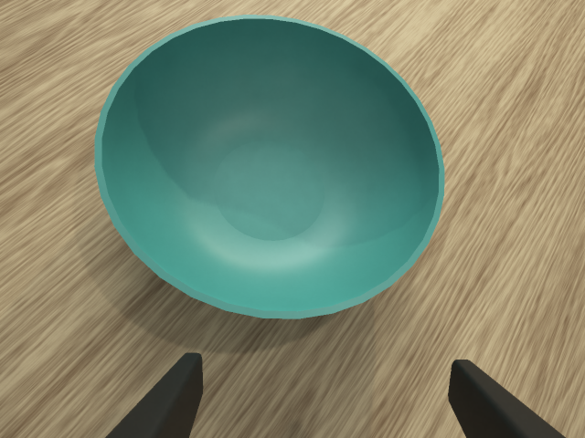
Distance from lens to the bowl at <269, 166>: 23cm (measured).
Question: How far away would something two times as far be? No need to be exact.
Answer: 46cm

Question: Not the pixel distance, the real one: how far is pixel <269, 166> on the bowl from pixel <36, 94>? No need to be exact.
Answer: approximately 14cm

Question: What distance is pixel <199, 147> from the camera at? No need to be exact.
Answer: approximately 22cm

